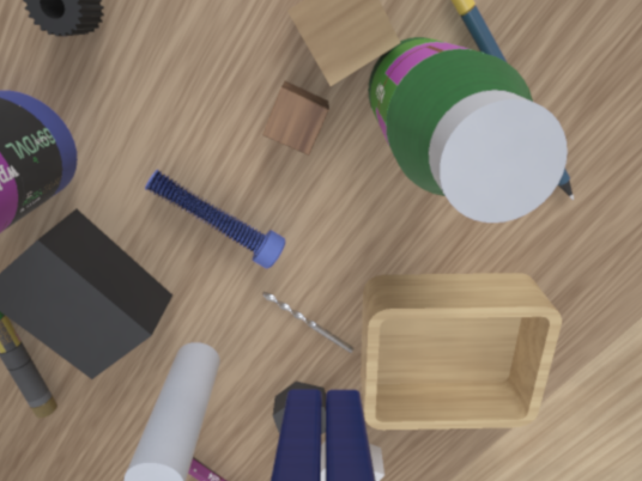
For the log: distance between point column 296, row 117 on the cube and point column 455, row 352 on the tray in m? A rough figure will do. 0.17
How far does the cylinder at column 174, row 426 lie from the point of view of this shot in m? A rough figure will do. 0.23
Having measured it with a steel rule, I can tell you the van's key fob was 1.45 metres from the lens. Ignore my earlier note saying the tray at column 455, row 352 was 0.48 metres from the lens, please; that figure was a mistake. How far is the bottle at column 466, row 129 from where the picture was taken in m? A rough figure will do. 0.11
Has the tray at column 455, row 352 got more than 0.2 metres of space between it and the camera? Yes.
